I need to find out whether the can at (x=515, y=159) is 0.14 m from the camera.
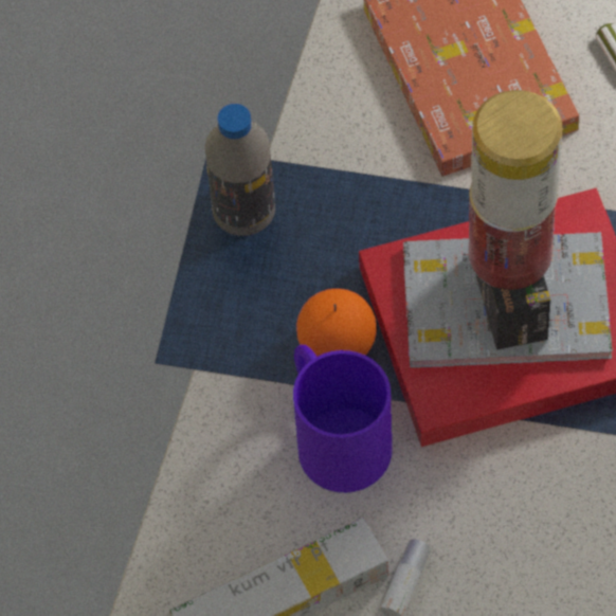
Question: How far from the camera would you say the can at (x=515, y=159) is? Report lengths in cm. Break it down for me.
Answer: Real size ≈ 7.1 cm
Edges: (472, 158), (559, 160)
Apparent size = √((559 - 472)² + (160 - 158)²) = 87 px
Focal length ≈ 3040 px
Distance = focal length × real size / apparent size = 3040 × 7.1 / 87 = 248.1 cm
